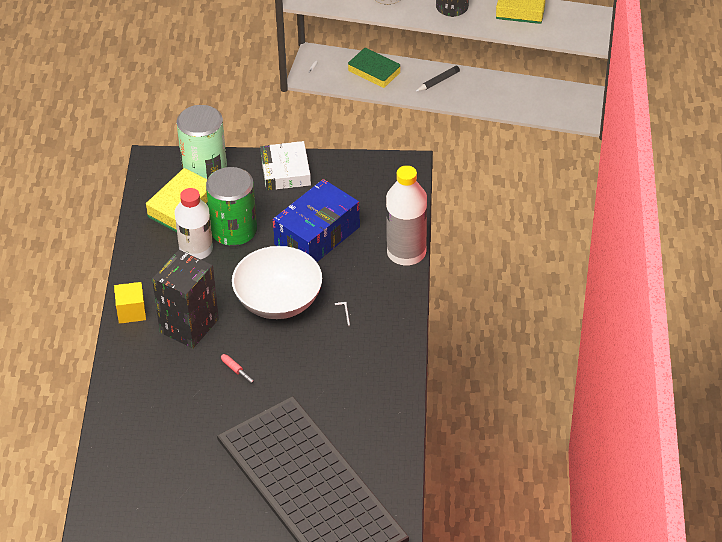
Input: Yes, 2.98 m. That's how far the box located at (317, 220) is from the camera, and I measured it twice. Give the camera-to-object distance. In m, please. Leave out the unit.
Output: 2.98
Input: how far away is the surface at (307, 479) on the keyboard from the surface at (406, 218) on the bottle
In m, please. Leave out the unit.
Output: 0.45
